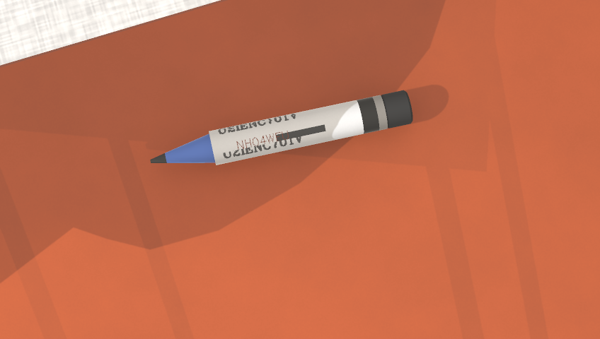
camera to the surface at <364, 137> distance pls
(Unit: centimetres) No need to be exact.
It's 66 centimetres away.
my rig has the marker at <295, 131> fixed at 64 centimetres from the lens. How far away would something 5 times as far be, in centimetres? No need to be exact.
It works out to 320 centimetres.
